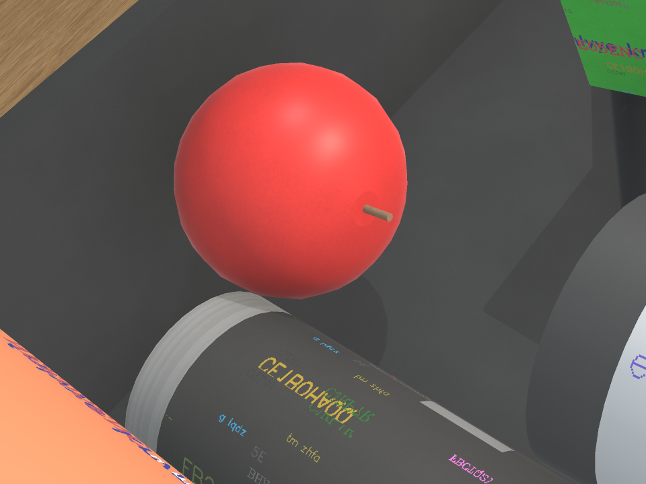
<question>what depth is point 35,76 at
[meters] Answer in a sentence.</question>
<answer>The camera is separated from point 35,76 by 1.657 metres.</answer>
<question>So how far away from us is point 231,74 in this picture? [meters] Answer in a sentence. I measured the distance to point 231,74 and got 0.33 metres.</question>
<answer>The scene depth at point 231,74 is 0.33 metres.</answer>
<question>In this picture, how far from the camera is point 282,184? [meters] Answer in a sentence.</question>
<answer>The depth of point 282,184 is 0.273 metres.</answer>
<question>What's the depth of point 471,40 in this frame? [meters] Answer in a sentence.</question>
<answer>Point 471,40 is at a depth of 0.431 metres.</answer>
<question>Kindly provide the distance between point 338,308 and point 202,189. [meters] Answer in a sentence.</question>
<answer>As the crow flies, point 338,308 to point 202,189 is 0.094 metres.</answer>
